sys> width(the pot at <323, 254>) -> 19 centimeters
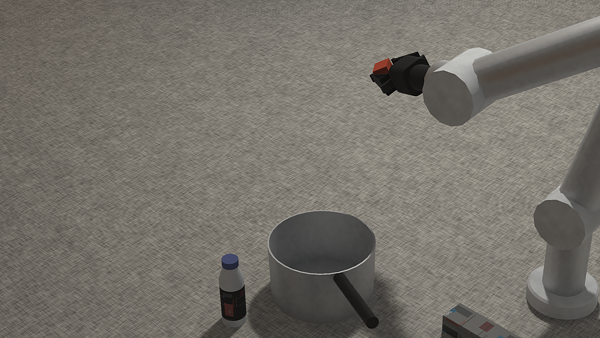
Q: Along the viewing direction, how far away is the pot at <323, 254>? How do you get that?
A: Actual span = 19.0 cm (given)
Edges: (269, 272), (374, 268)
Span in the image = √((374 - 269)² + (272 - 268)²) = 105 px
Focal length ≈ 1020 px
Depth = focal length × actual span / span in the image = 1020 × 19.0 / 105 = 184.6 cm
